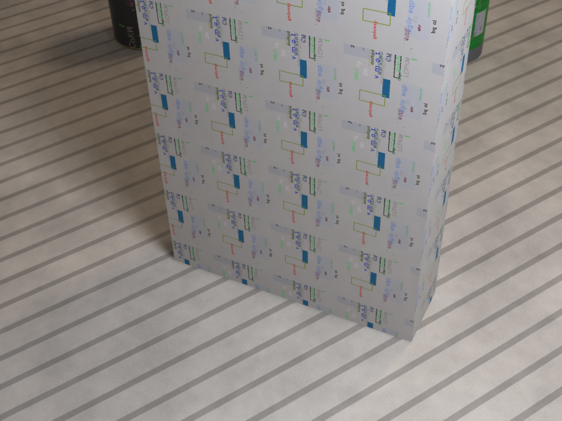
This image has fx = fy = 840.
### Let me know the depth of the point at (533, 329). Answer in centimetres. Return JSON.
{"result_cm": 61.3}

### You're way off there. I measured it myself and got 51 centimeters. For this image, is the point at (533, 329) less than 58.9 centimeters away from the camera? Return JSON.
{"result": true}

